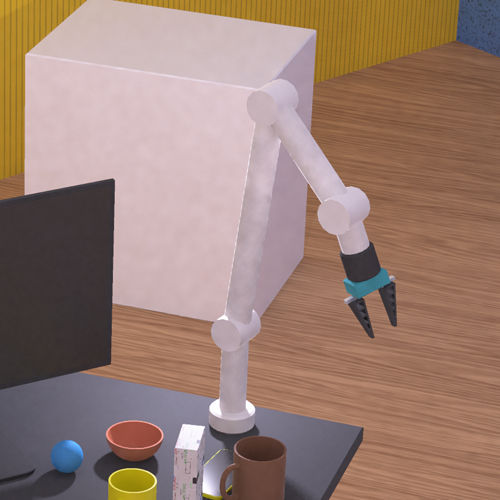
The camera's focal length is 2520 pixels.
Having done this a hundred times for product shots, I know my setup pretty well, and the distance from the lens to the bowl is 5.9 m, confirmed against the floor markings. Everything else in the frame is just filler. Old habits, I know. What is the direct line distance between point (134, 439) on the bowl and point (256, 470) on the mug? 0.42 m.
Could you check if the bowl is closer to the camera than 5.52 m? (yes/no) No.
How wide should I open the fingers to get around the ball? 0.07 m.
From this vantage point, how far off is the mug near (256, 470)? 5.59 m.
